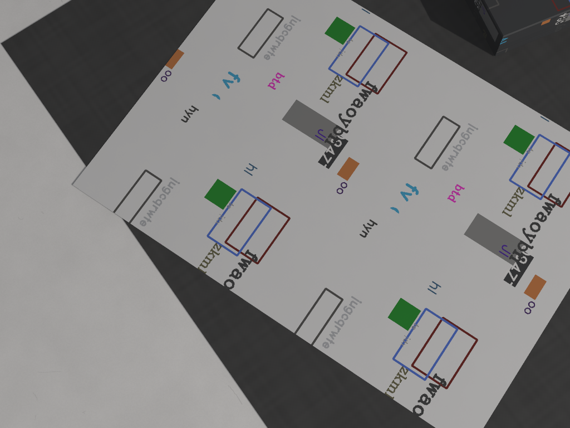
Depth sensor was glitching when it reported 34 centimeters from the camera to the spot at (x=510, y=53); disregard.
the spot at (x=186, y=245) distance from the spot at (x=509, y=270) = 20 centimeters.
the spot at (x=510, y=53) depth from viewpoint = 73 centimeters.
